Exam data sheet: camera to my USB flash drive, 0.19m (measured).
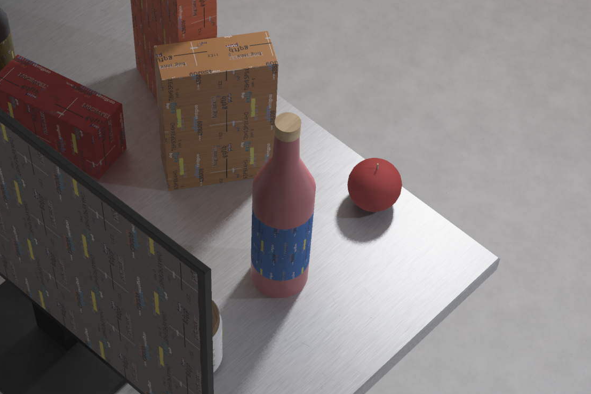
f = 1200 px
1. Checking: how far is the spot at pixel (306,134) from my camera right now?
Around 1.73m.
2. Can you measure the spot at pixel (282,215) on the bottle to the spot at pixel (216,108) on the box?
Around 0.21m.
